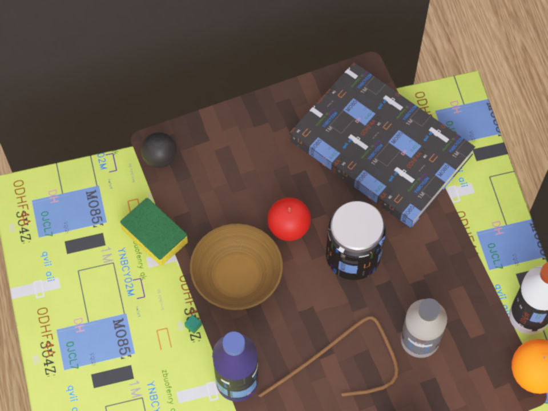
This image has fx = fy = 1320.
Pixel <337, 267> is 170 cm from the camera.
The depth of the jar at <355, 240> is 164 cm.
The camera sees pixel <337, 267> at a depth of 170 cm.
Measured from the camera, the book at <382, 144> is 178 cm away.
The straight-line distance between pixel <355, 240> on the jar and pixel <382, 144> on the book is 20 cm.
